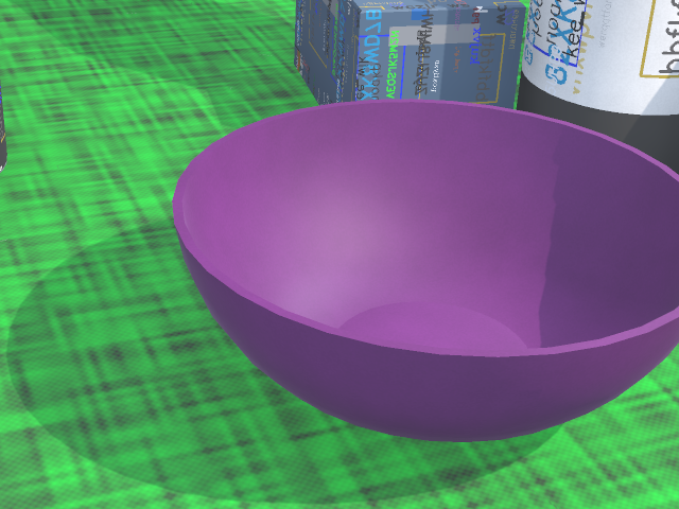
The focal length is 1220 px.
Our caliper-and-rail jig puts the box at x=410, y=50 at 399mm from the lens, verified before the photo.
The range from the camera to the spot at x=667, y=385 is 306mm.
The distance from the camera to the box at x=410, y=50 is 399mm.
